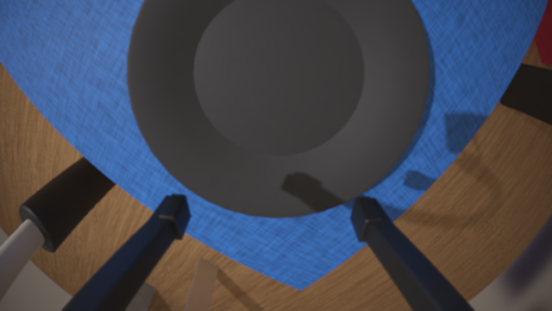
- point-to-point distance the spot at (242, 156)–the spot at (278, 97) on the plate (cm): 4.8
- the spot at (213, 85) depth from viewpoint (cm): 14
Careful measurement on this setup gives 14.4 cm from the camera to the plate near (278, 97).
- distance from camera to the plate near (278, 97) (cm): 14.4
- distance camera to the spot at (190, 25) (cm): 12
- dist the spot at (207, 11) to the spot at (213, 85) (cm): 4.9
